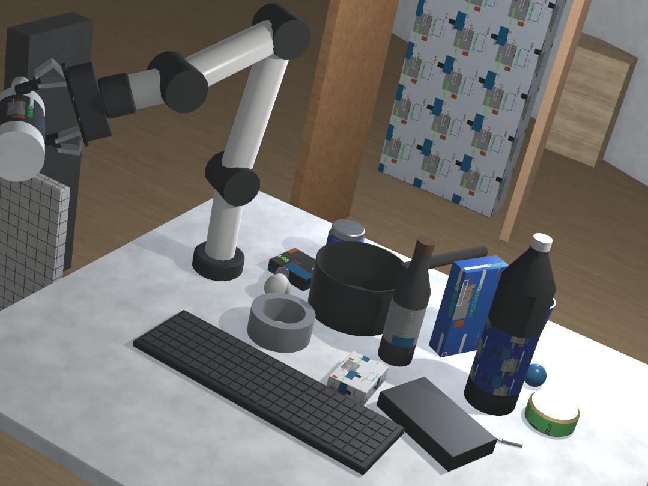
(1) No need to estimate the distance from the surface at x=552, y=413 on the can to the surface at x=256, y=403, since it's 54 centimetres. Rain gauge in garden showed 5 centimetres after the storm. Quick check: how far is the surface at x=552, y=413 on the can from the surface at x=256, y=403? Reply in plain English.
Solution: The 3D distance between the surface at x=552, y=413 on the can and the surface at x=256, y=403 comes to 54 centimetres.
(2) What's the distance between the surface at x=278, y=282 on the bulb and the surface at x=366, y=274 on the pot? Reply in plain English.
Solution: The vector from the surface at x=278, y=282 on the bulb to the surface at x=366, y=274 on the pot has a length of 21 centimetres.
